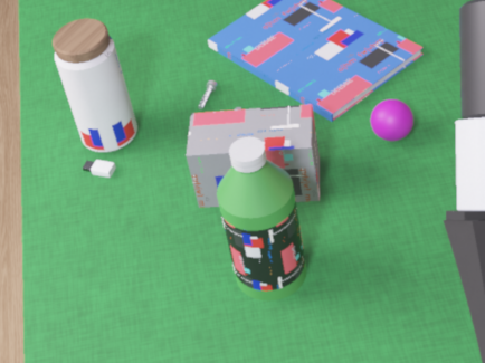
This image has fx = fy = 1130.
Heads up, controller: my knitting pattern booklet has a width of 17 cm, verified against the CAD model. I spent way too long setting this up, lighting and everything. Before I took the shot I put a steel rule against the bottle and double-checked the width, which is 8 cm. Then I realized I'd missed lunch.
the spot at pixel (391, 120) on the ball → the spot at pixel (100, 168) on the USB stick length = 38 cm
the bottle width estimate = 8 cm
